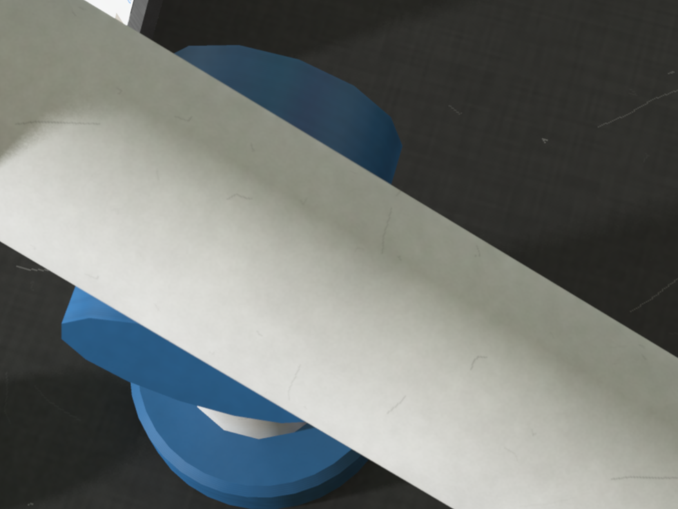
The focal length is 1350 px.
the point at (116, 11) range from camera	60.7 cm.
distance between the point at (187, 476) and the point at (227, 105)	25.2 cm.
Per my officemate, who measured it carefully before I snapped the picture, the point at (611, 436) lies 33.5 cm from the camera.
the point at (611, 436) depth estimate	33.5 cm.
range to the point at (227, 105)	34.3 cm.
